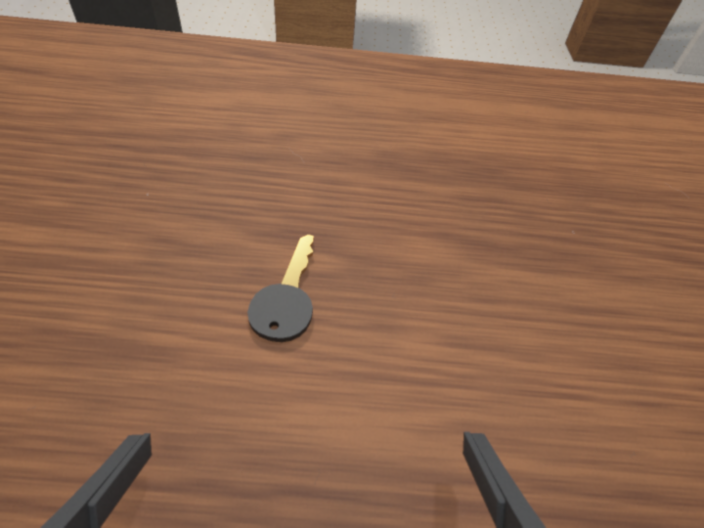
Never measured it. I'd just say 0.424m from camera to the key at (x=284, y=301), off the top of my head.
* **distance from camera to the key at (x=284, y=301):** 0.196m
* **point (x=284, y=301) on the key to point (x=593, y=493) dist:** 0.131m
